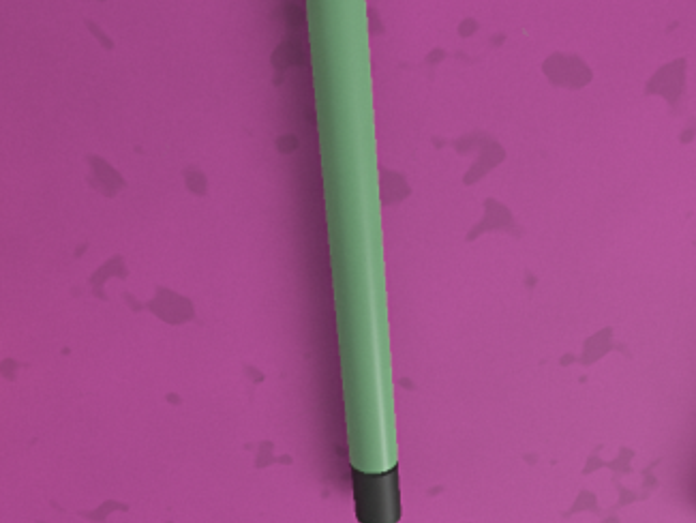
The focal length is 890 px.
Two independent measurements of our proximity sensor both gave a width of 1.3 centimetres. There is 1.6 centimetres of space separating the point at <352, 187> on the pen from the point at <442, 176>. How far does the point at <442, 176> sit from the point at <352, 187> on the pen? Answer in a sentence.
It comes to 1.6 centimetres.
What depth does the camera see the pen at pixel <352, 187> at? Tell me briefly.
Depth: 12 centimetres.
